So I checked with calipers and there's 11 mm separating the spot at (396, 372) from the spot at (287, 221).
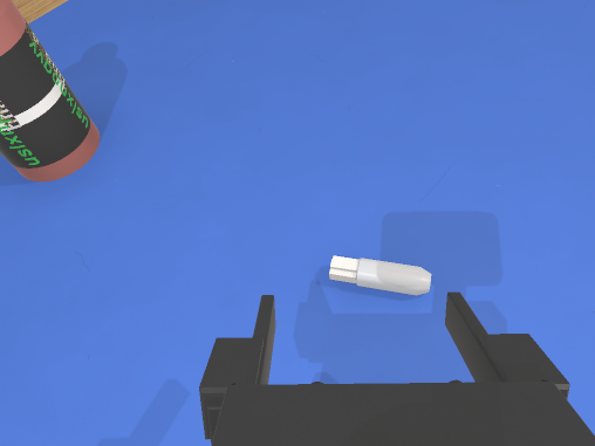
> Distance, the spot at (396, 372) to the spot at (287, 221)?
I think there's been a mix-up: it looks like 11.1 cm, not 11 mm.
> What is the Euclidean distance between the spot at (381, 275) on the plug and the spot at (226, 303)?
8.8 cm
